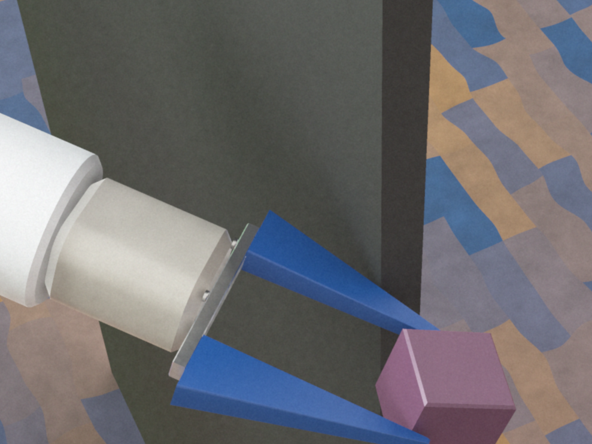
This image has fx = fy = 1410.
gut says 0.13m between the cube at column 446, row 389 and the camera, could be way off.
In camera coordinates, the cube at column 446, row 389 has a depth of 0.56m.
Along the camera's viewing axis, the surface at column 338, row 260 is 0.61m out.
